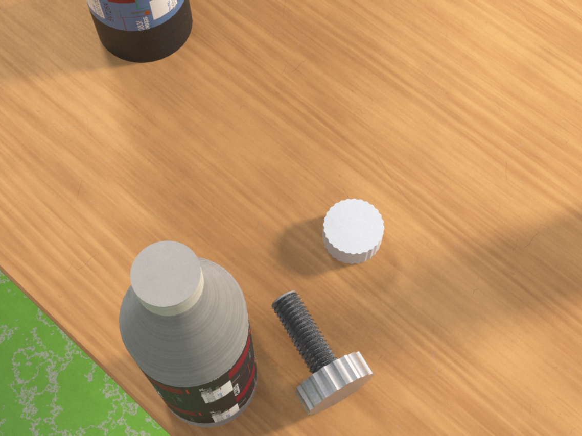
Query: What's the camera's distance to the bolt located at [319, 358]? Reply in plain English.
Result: The bolt located at [319, 358] sits 49.4 centimeters from the camera.
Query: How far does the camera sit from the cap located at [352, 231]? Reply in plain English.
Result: The depth at the cap located at [352, 231] is 54.2 centimeters.
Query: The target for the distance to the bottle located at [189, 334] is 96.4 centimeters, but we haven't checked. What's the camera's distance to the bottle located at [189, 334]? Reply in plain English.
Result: The camera sees the bottle located at [189, 334] at a depth of 36.2 centimeters.
